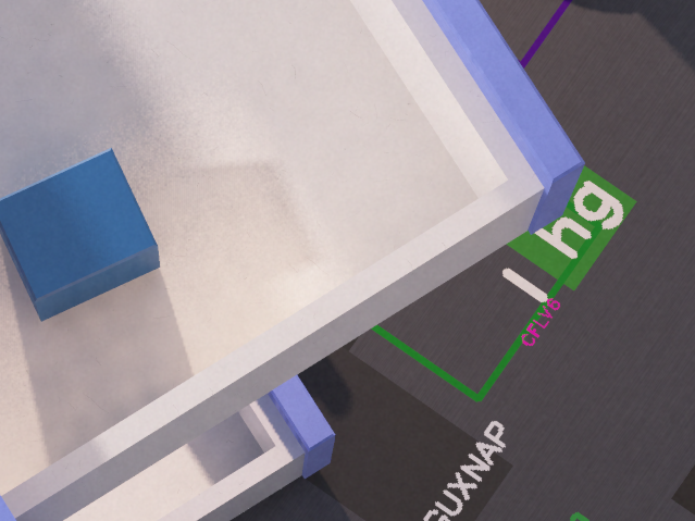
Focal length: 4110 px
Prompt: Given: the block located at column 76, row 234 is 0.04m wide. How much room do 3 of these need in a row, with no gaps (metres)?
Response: 0.12m

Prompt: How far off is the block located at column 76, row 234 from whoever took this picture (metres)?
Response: roughly 1.21m

